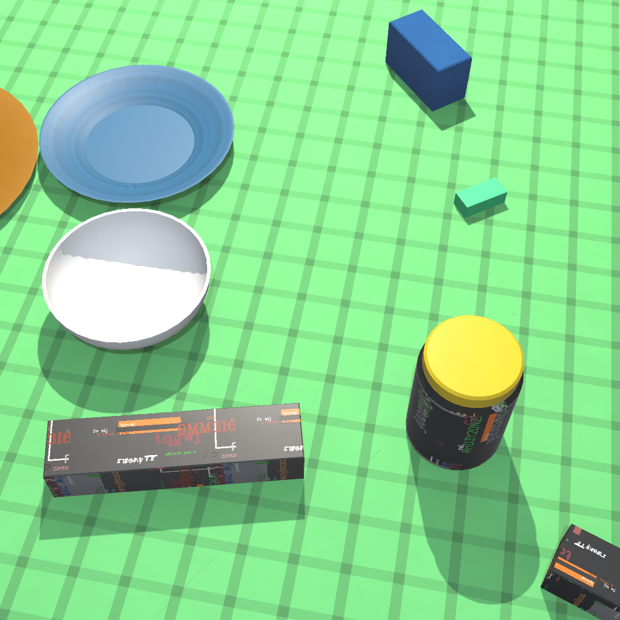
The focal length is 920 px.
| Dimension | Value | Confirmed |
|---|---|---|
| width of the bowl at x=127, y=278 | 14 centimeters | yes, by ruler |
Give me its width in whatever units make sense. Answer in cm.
14

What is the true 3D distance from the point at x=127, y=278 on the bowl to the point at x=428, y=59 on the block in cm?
37.4

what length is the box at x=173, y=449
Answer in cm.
19.4

